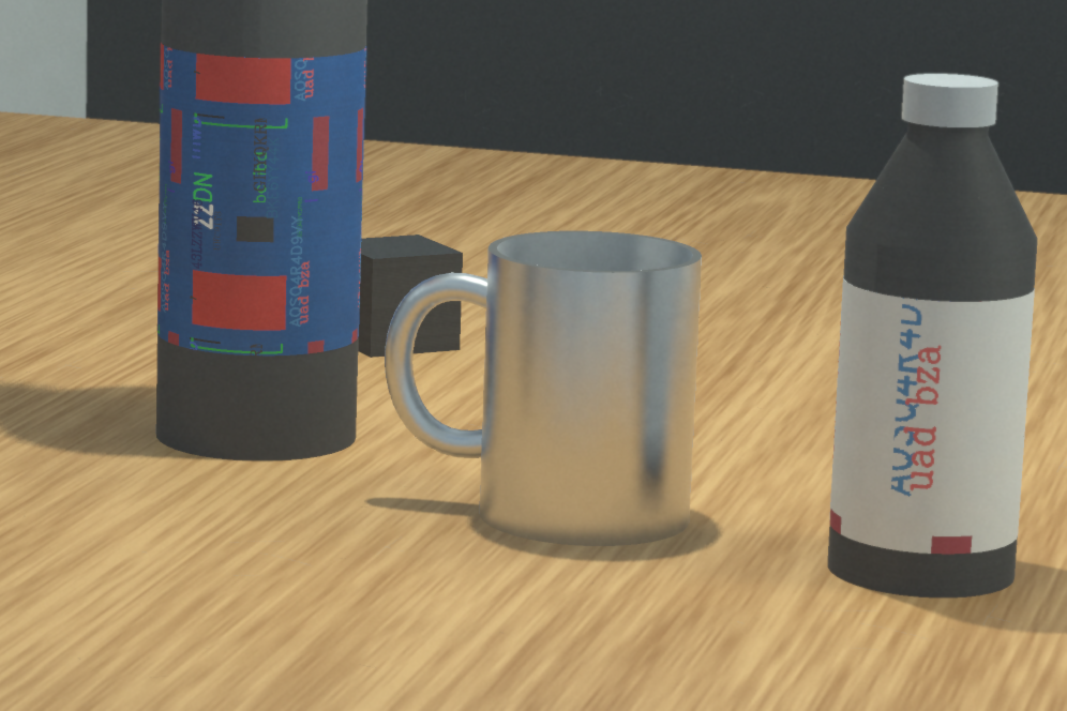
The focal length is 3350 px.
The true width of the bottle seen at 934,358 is 2.4in.
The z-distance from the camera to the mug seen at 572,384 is 44.4in.
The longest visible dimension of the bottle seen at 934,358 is 6.7in.
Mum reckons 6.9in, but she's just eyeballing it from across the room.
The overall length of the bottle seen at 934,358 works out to 6.7in.
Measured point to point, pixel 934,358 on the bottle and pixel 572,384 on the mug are 4.9in apart.
